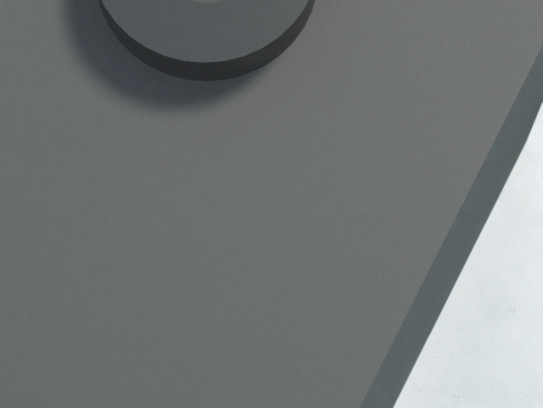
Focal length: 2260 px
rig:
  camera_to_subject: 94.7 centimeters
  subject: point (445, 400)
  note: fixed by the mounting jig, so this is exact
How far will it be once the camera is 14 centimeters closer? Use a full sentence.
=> That comes to 80.7 centimeters.
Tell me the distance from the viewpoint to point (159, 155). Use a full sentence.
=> The camera sees point (159, 155) at a depth of 60.9 centimeters.
